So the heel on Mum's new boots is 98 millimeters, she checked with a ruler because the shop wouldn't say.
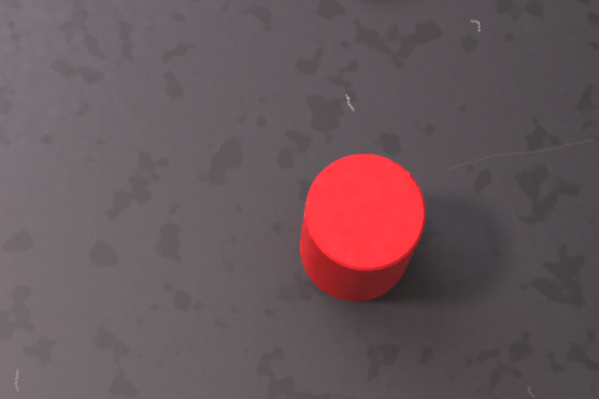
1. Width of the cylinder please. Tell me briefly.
Around 27 millimeters, I'd say.
